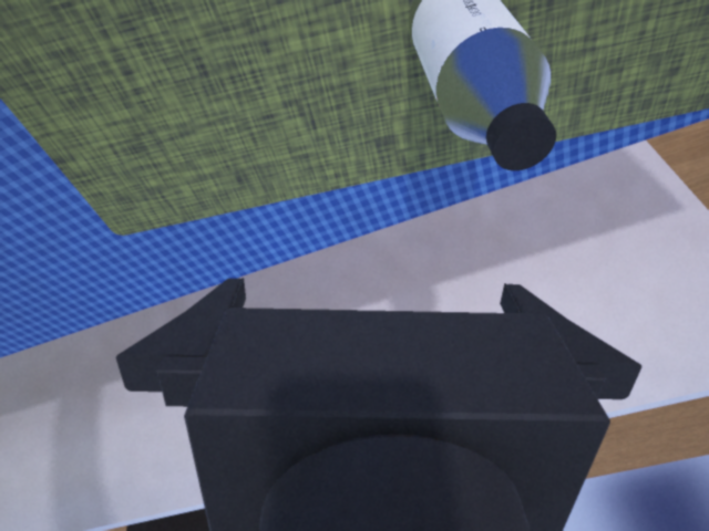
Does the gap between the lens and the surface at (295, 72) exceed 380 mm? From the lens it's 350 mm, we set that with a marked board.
no
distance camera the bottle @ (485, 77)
The camera is 234 mm from the bottle @ (485, 77).
